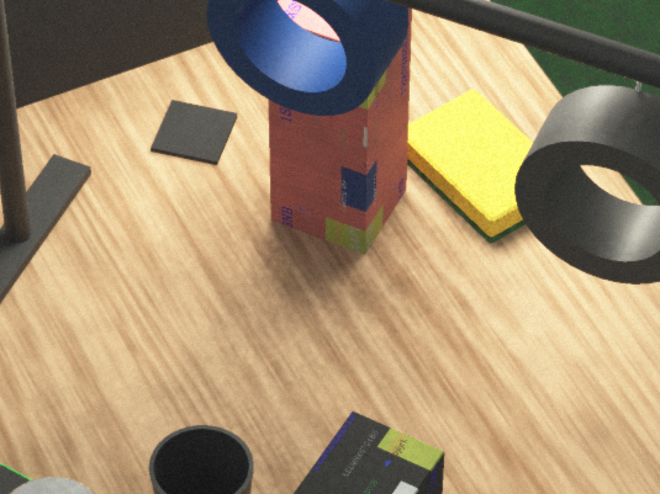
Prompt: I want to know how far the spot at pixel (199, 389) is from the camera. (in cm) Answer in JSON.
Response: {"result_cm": 198}

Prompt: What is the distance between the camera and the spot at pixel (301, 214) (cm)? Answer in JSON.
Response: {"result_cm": 206}

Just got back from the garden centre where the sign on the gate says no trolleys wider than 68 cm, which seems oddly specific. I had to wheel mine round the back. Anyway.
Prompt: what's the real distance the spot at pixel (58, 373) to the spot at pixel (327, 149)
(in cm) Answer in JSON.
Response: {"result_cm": 24}

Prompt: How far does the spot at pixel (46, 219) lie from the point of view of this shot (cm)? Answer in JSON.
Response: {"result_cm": 207}

